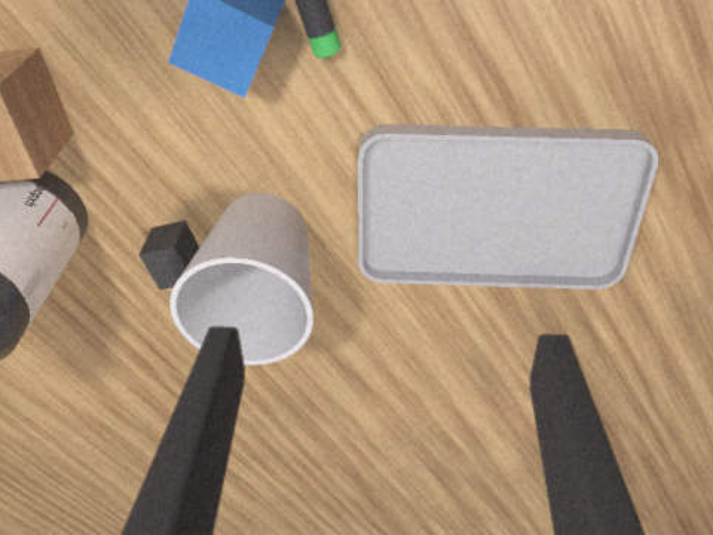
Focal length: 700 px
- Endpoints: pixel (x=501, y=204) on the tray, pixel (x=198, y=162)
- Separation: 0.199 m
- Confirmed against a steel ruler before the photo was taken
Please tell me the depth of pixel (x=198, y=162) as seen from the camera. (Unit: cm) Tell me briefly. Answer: 45.4cm from the camera.
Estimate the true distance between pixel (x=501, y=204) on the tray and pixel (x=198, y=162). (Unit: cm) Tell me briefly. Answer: From what you told me, 19.9cm.
